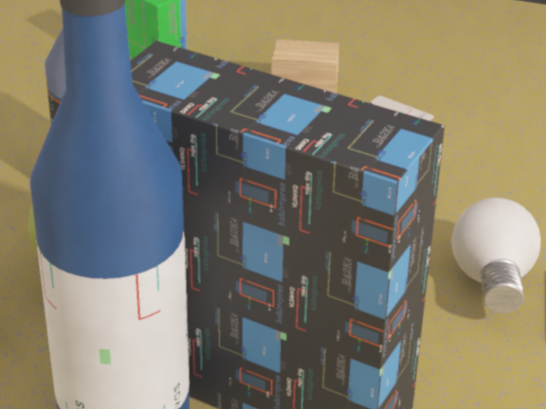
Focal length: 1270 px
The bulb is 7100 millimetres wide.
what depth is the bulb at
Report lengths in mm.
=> Around 822 millimetres.
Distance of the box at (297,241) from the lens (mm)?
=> I'd say 659 millimetres.
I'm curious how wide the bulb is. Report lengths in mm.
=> That 7100 millimetres doesn't fit this picture. I'd estimate 55 millimetres.
